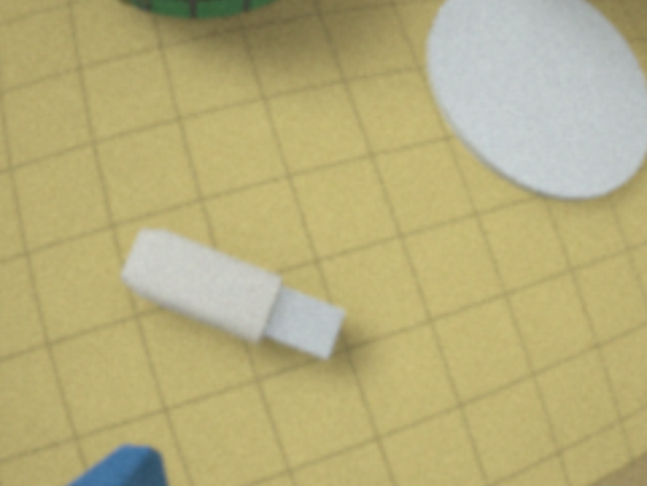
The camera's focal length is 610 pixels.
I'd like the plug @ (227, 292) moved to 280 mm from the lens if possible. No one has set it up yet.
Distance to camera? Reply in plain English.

Maybe 152 mm.

